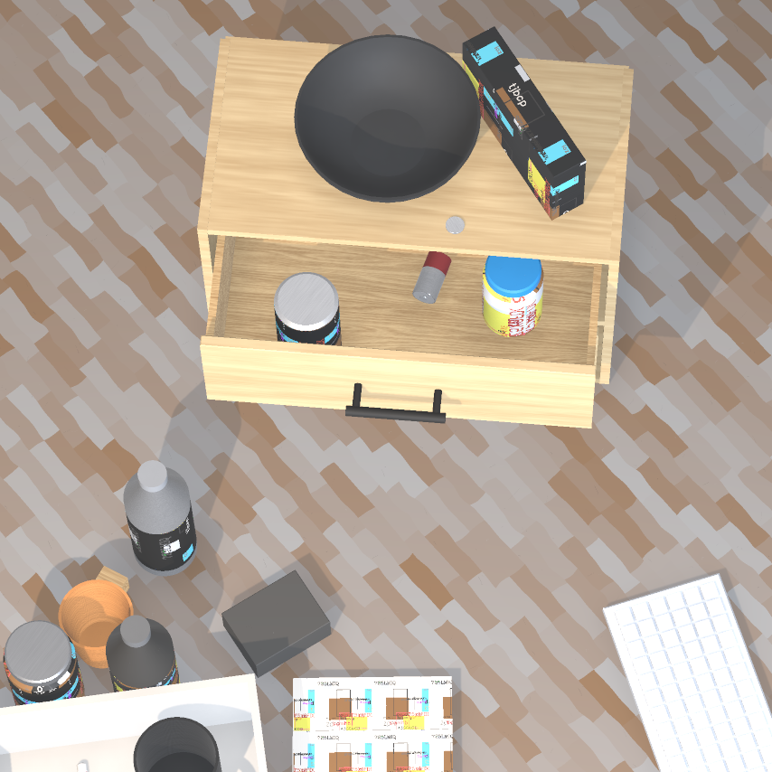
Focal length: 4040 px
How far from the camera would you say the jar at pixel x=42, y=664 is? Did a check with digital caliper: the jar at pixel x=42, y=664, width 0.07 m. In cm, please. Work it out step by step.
Real size ~ 7.0 cm (given)
Edges: (5, 671), (75, 654)
Size in pixels = sqrt((75 - 5)**2 + (671 - 654)**2) = 72 px
Distance from the camera = focal length * real size / size in pixels = 4040 * 7.0 / 72 = 392.8 cm
